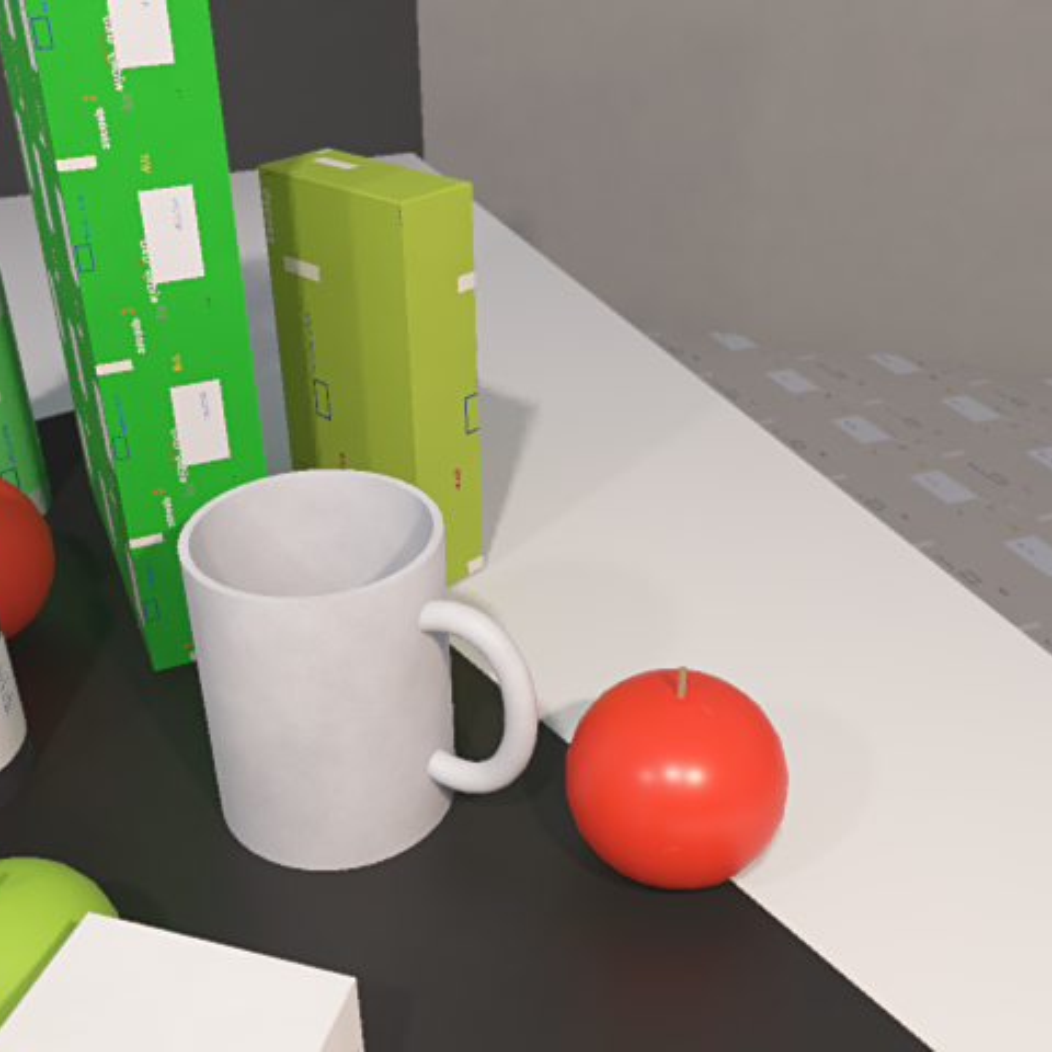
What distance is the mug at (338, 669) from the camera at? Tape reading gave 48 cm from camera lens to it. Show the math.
Distance = 48.0 cm (as stated)
There's nothing to calculate: the depth is 48.0 cm.
